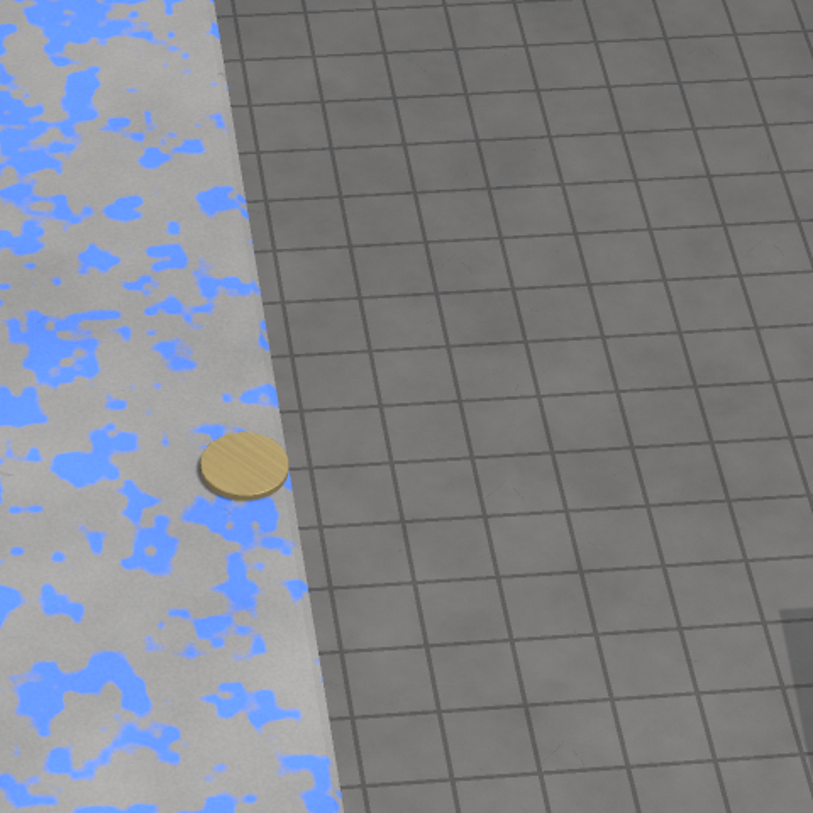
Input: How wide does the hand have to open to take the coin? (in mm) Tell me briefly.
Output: Somewhere near 19 mm.
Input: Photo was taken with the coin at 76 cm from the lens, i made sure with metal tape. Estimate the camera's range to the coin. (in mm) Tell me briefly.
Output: Depth: 760 mm.
